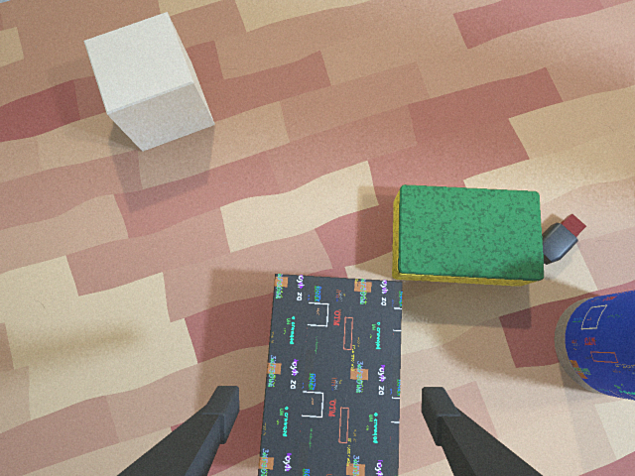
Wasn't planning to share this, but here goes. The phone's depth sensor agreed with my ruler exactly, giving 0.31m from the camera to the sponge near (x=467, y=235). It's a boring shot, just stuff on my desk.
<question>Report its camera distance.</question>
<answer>0.31m</answer>
